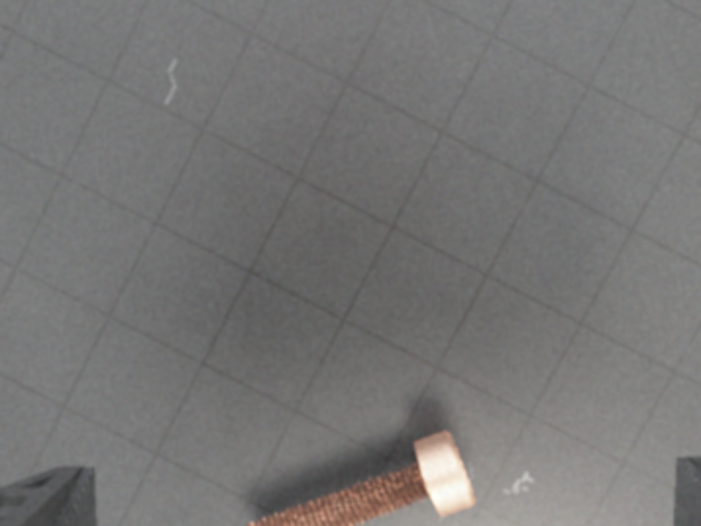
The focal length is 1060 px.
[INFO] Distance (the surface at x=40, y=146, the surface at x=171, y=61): 2.4 cm
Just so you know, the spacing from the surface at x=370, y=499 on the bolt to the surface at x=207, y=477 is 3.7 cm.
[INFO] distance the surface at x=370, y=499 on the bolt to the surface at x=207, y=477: 3.7 cm
